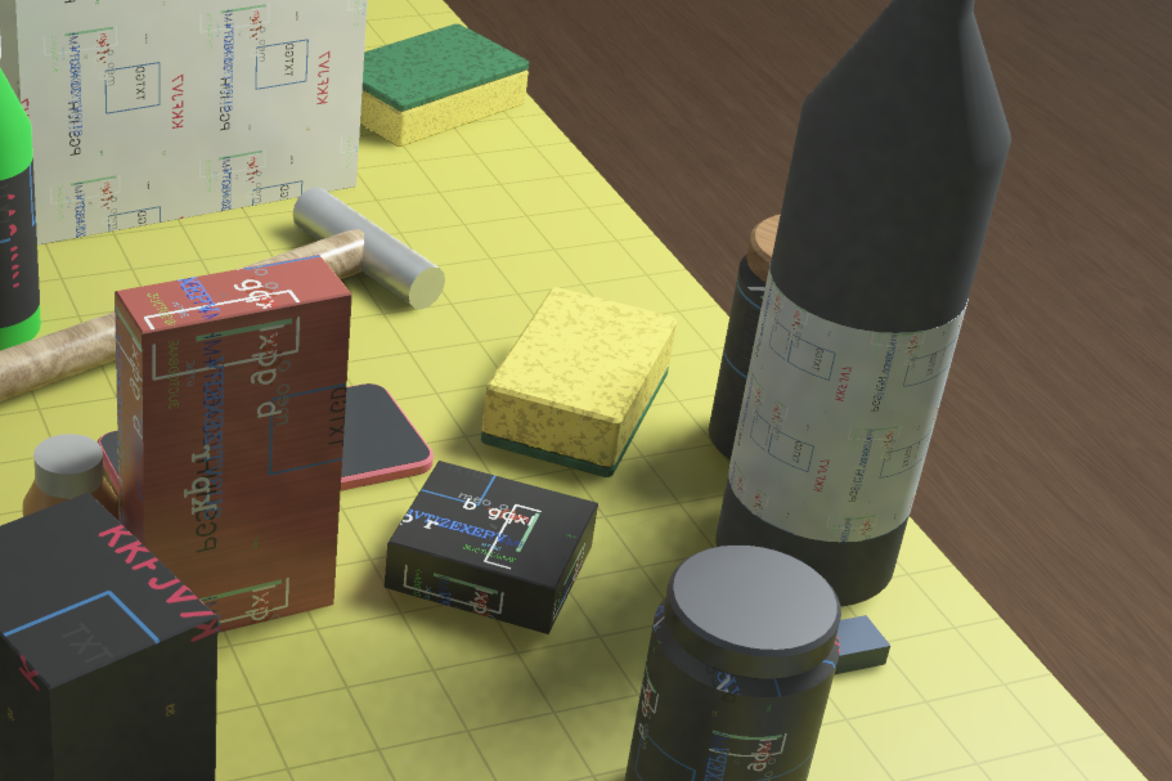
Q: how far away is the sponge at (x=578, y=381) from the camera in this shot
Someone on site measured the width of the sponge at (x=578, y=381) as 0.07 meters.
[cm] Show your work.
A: True span = 7.0 cm, as given
Endpoints: (504, 360), (653, 401)
Span in the image = sqrt((653 - 504)^2 + (401 - 360)^2) = 155 px
Focal length ≈ 2080 px
Depth = focal length * true span / span in the image = 2080 * 7.0 / 155 = 93.9 cm
